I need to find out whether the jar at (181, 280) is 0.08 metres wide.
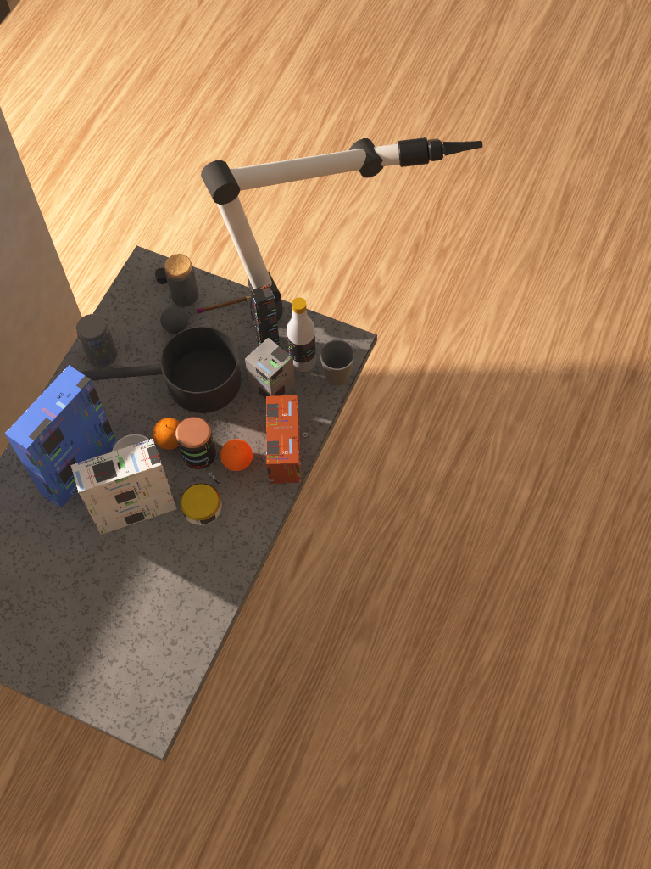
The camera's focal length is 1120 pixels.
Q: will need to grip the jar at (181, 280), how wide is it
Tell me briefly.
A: It's about 0.06 metres across.
